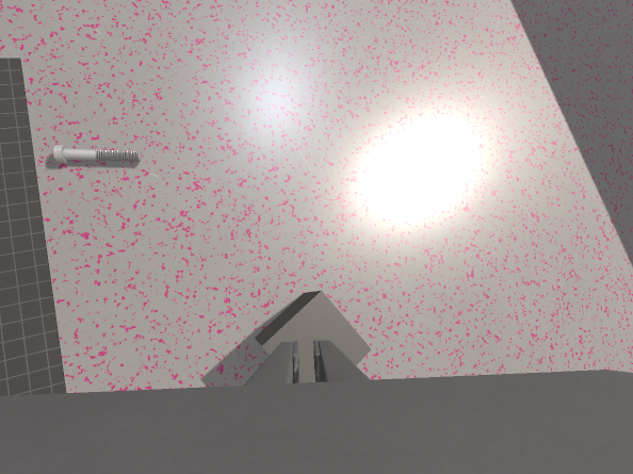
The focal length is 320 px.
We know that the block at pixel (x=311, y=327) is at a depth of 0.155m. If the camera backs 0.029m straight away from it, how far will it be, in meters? That comes to 0.184m.
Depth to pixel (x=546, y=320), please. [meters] That's 0.242m.
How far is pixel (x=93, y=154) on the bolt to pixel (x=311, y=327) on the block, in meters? Straight line: 0.149m.
